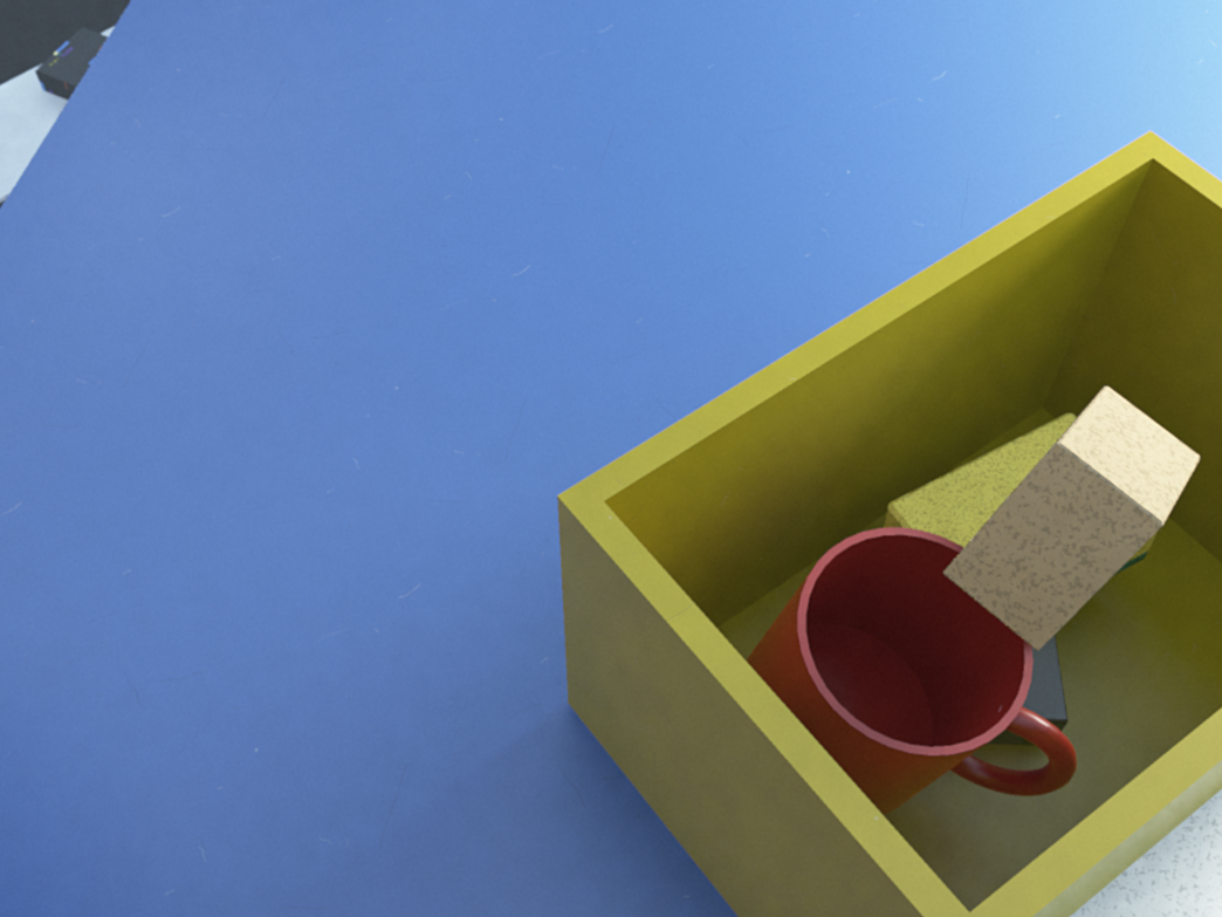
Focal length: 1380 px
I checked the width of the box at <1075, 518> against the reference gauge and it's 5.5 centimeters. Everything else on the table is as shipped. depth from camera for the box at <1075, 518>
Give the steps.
Actual size = 5.5 cm (as stated)
Edge pixels: (1026, 475), (1125, 562)
Apparent size = √((1125 - 1026)² + (562 - 475)²) = 132 px
Distance = focal length × actual size / apparent size = 1380 × 5.5 / 132 = 57.5 cm
